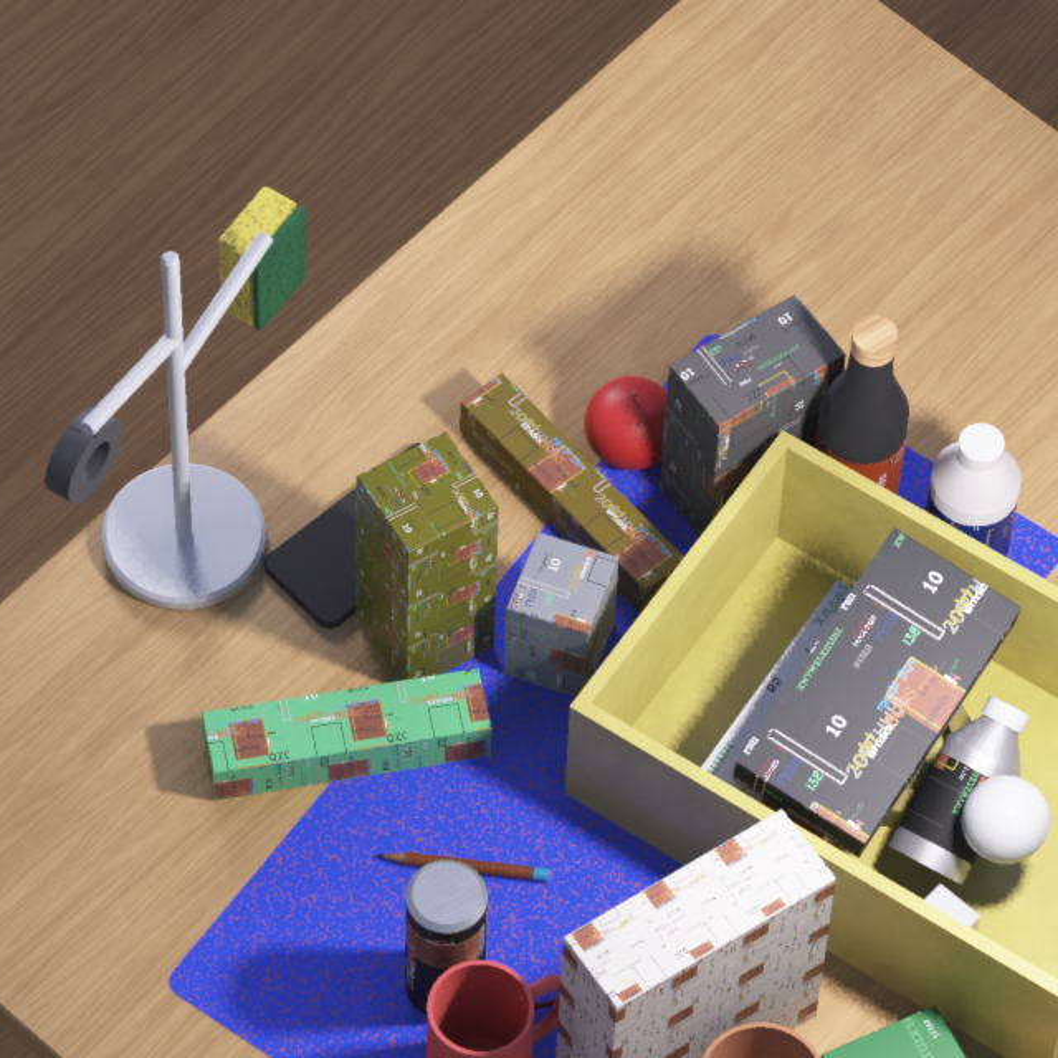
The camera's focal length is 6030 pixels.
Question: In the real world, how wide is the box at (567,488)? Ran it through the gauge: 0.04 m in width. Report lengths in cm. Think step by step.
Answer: Actual size = 4.0 cm (your figure)
There's nothing to calculate: the width is 4.0 cm.
